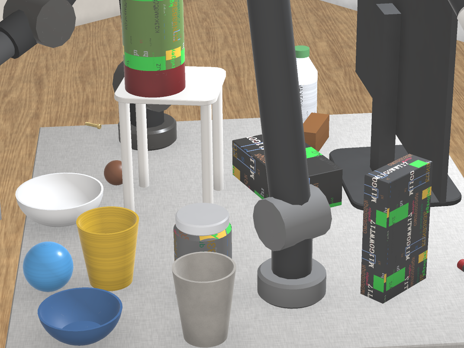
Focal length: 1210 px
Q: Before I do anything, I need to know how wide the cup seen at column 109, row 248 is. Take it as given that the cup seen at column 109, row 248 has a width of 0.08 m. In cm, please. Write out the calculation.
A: True size = 8.0 cm (given)
There's nothing to calculate: the width is 8.0 cm.
